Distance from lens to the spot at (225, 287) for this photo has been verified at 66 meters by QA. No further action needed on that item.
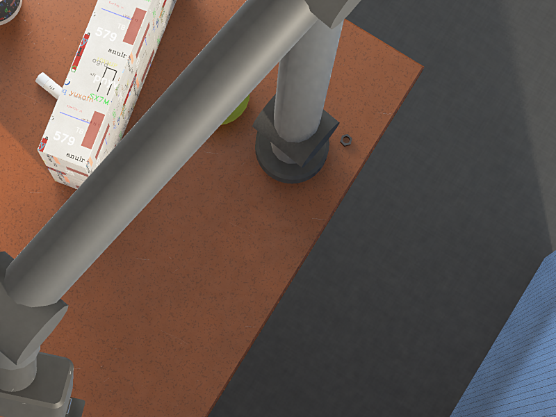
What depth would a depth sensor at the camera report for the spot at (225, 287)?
About 2.07 meters, going by the photo. Is 66 meters a typo?

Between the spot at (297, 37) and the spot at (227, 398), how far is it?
Looks like 1.43 meters.

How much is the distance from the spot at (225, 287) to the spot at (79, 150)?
Estimated: 0.28 meters.

